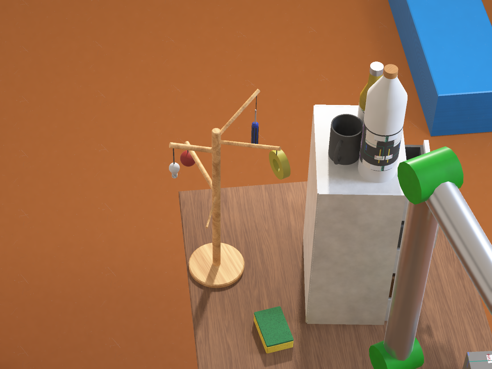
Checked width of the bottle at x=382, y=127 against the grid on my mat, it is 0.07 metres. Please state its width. 0.07 metres wide.
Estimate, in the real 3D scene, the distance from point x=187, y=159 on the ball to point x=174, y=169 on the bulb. Straight line: 0.17 metres.
